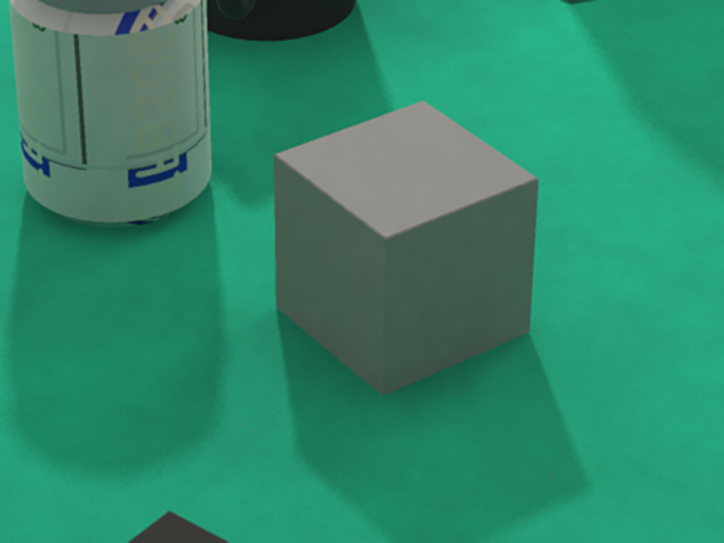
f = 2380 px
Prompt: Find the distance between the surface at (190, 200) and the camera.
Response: roughly 30.8 inches

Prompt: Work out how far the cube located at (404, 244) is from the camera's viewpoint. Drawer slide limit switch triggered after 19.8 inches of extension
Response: roughly 26.7 inches

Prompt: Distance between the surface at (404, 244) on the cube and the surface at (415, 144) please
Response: roughly 1.9 inches

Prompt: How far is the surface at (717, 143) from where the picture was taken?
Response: roughly 32.6 inches

